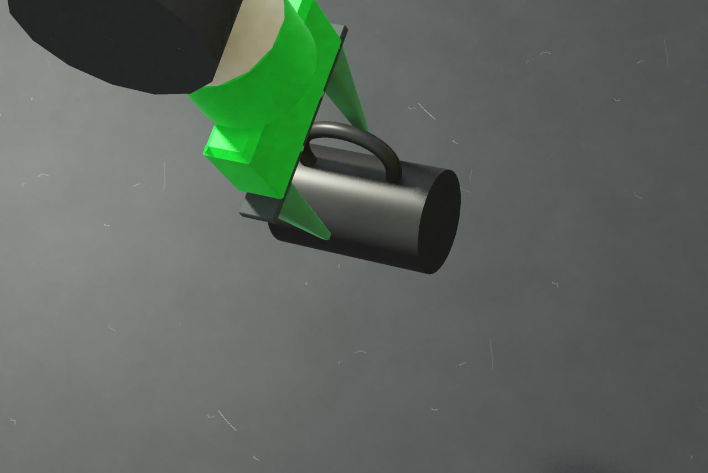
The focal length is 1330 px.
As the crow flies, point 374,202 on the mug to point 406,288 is 11.6 inches.
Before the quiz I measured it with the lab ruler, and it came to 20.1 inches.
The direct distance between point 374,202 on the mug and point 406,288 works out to 20.1 inches.
